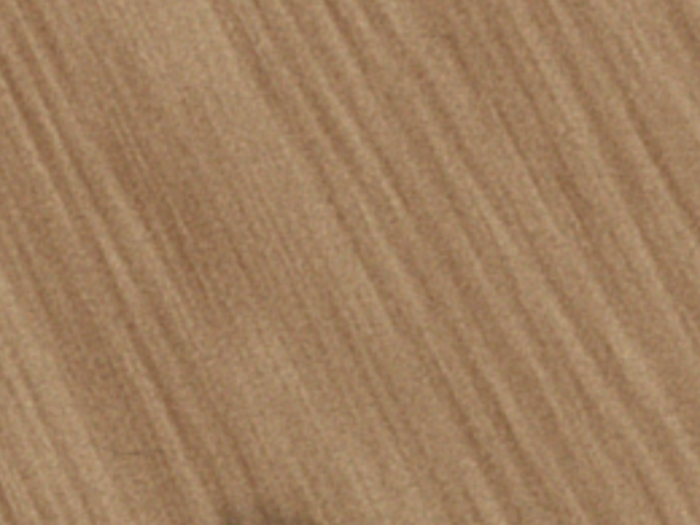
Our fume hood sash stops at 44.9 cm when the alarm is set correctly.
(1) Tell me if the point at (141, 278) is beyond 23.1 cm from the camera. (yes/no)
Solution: No
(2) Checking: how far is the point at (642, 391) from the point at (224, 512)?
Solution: 6.8 cm
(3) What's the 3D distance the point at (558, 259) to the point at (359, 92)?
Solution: 4.1 cm
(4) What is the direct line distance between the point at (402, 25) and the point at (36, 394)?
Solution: 8.6 cm
